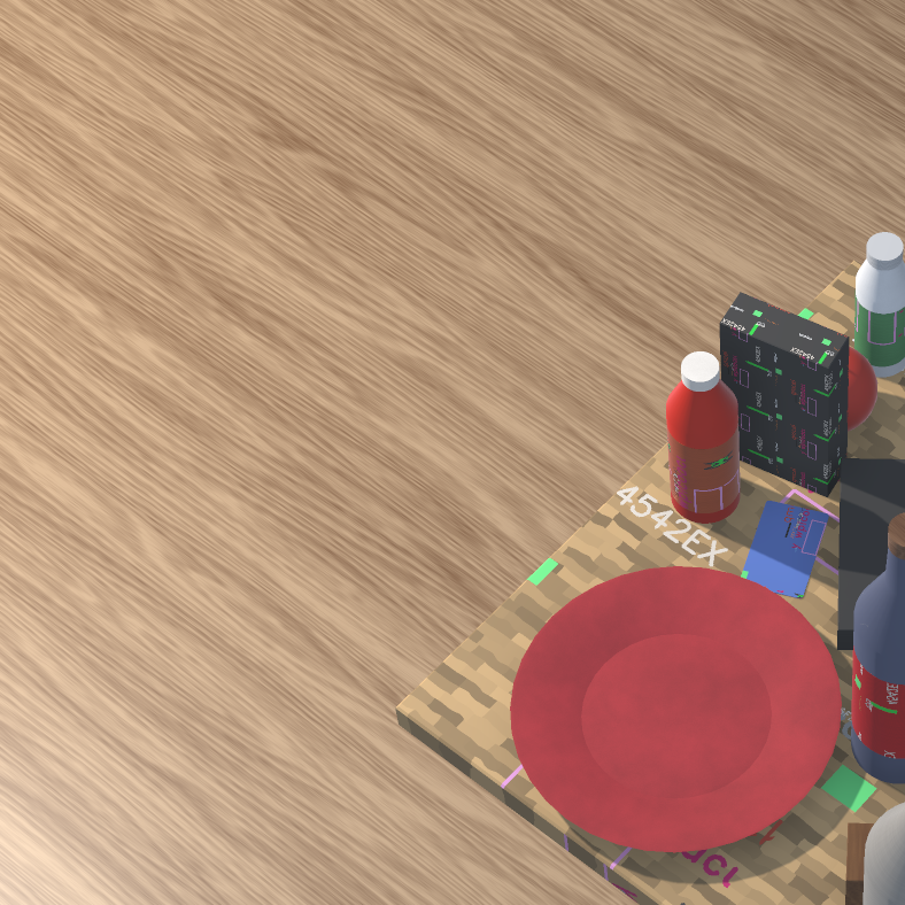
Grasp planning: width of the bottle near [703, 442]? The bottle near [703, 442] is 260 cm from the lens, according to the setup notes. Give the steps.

Depth = 260.0 cm (from the question)
Edges: (668, 438), (738, 436)
Size in the image = √((738 − 668)² + (438 − 436)²) = 70 px
Focal length ≈ 3290 px
True size = depth × size in the image ÷ focal length = 260.0 × 70 ÷ 3290 = 5.5 cm
